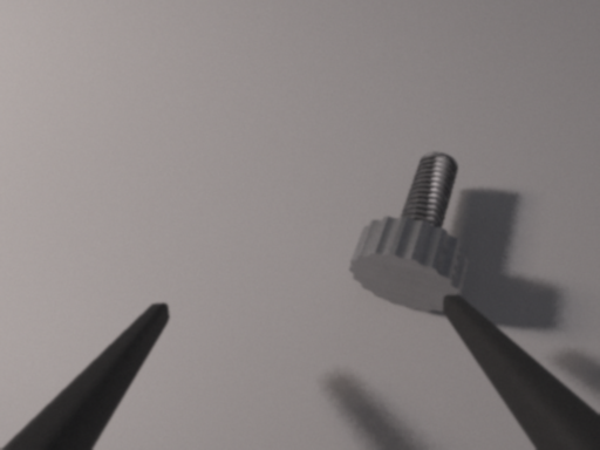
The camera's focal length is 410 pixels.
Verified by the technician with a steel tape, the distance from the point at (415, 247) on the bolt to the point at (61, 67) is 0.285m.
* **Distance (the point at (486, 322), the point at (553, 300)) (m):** 0.066
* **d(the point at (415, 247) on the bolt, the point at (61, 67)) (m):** 0.285
